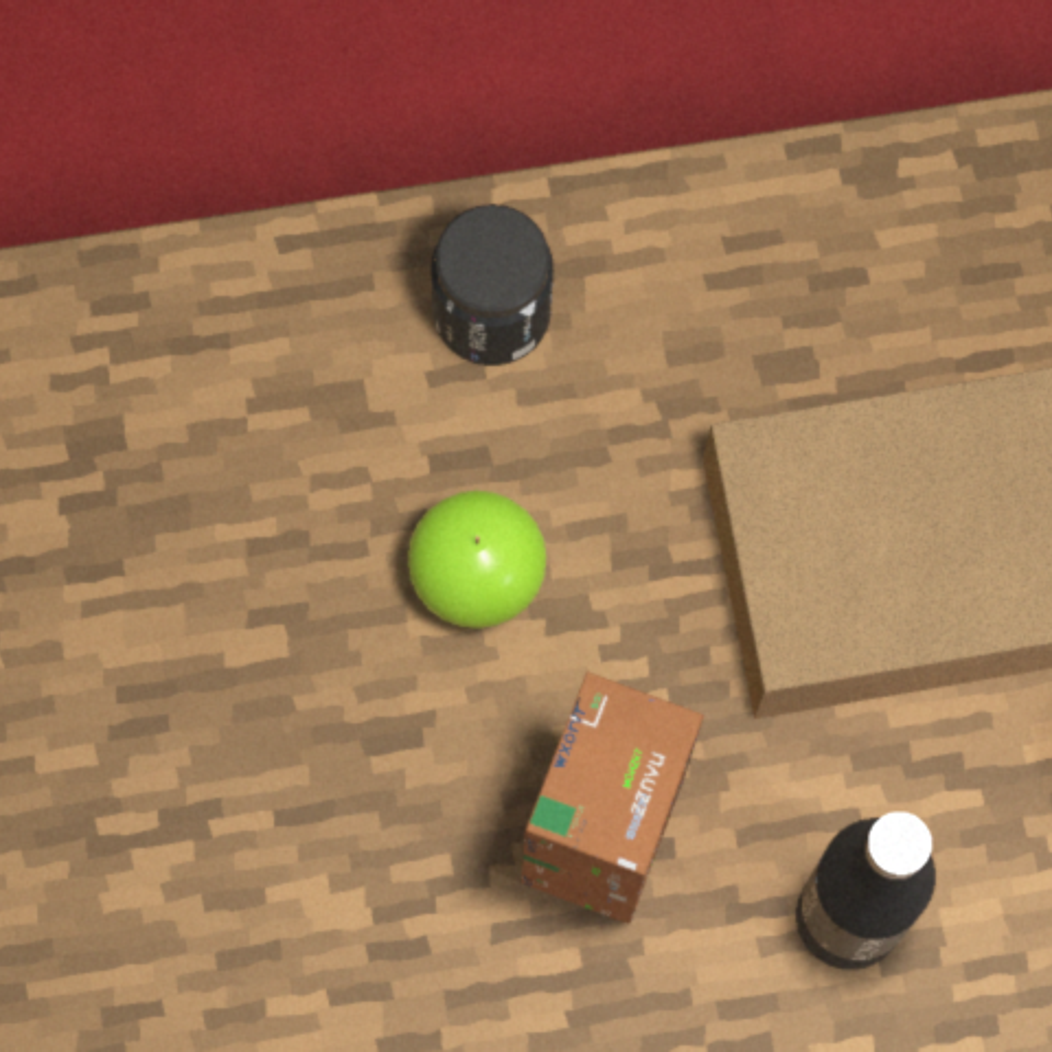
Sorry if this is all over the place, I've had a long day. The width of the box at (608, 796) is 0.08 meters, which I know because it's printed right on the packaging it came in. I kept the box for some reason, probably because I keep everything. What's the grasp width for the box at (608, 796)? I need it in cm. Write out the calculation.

Real size = 8.0 cm (from the question)
There's nothing to calculate: the width is 8.0 cm.
